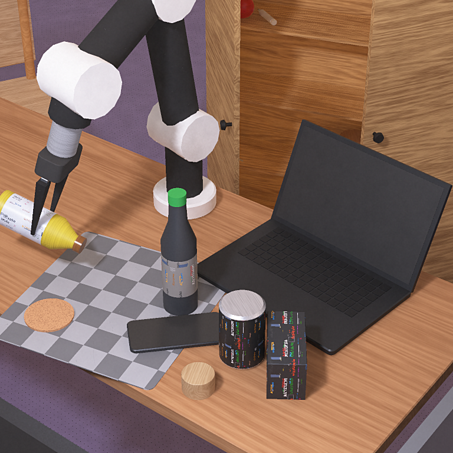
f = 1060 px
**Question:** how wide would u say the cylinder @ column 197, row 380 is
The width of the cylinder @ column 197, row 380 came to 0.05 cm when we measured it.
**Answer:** 0.05 cm can't be right. It looks like about 0.05 metres.

